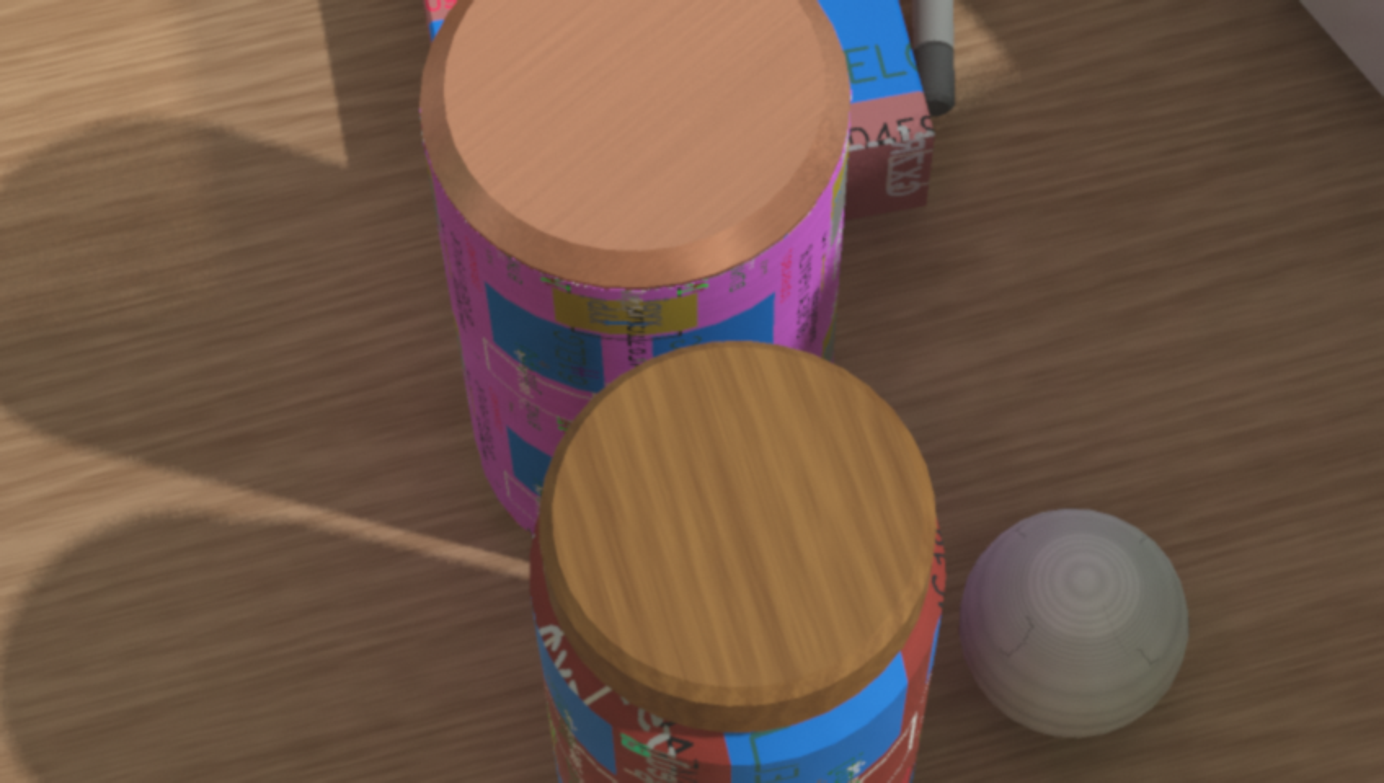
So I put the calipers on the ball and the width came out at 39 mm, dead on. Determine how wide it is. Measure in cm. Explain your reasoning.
Physical size = 3.9 cm, as given
No estimate is needed, so the answer is 3.9 cm.
